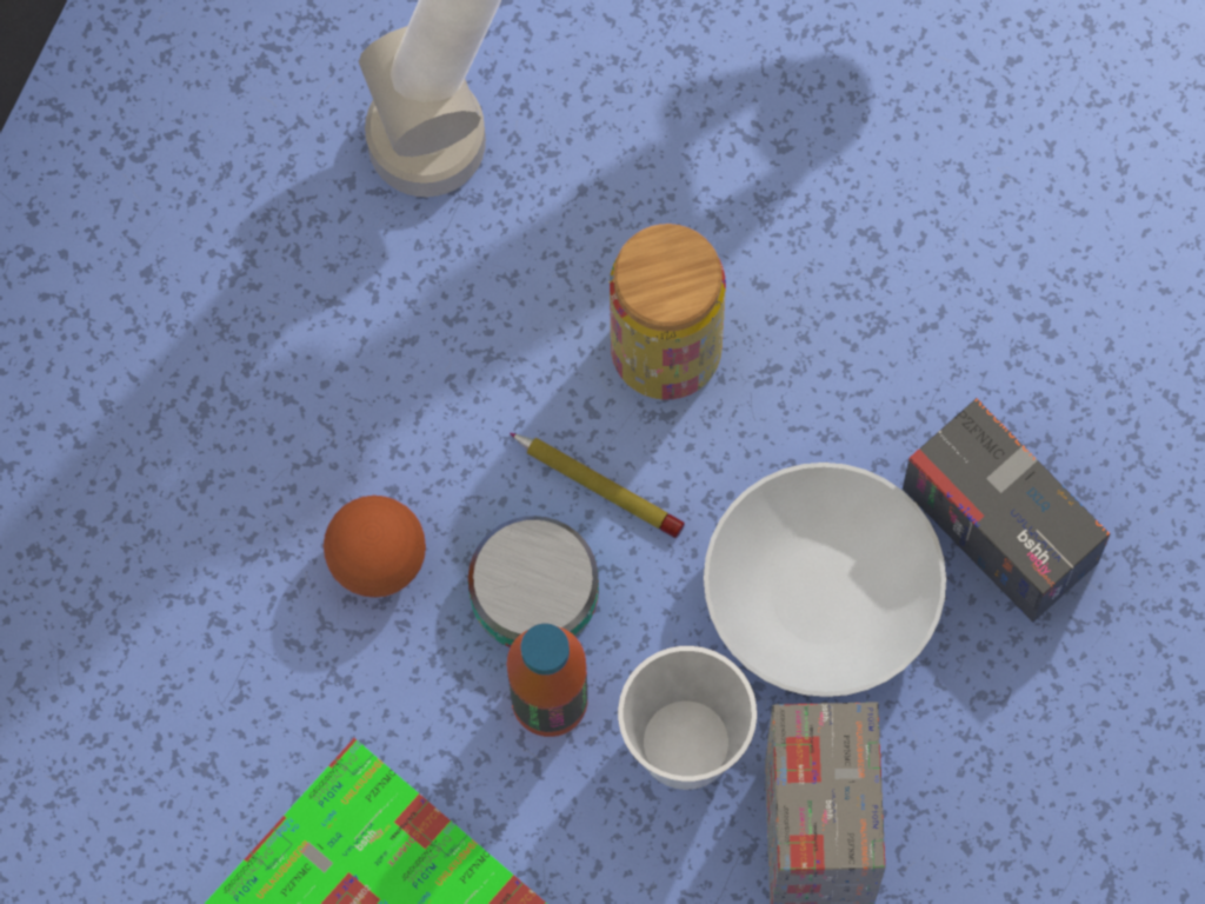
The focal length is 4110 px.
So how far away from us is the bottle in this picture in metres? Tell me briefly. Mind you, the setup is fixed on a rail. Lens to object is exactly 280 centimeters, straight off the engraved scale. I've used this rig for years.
From what you told me, 2.8 meters.
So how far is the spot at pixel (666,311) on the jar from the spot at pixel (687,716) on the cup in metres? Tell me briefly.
Straight line: 0.3 meters.
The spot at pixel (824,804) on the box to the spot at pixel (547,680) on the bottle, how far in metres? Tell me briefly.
Straight line: 0.21 meters.
